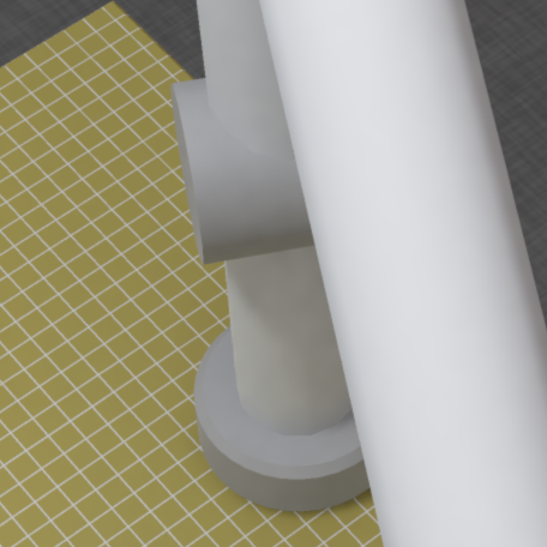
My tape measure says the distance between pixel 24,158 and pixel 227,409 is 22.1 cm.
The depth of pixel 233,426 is 106.3 cm.
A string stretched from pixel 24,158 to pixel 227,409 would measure 22.1 cm.
